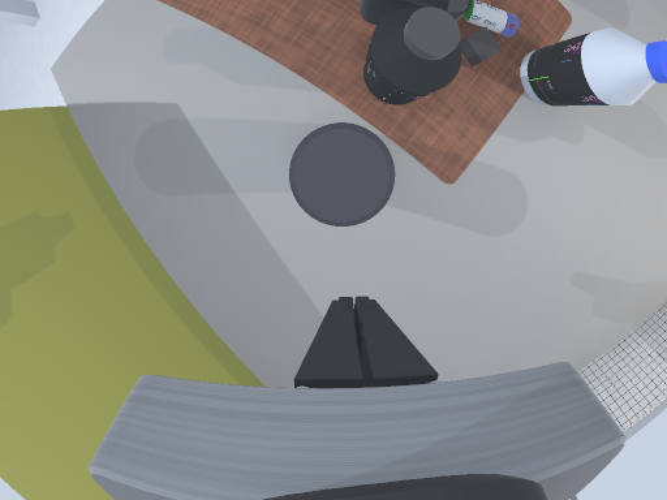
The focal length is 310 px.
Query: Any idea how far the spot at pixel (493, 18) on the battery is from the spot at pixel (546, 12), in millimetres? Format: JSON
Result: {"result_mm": 97}
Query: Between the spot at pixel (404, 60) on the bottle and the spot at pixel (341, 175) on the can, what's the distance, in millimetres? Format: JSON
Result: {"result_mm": 82}
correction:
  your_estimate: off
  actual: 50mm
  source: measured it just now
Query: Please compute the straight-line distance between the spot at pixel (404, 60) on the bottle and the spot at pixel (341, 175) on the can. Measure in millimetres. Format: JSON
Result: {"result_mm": 50}
